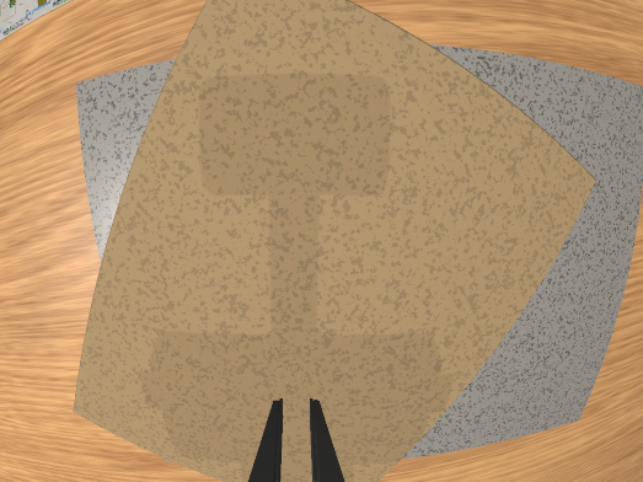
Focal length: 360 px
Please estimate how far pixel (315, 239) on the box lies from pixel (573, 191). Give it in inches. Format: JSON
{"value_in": 4}
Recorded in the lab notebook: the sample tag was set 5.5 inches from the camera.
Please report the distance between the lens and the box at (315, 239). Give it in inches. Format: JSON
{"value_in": 4.7}
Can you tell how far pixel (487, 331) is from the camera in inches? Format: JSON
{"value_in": 5.2}
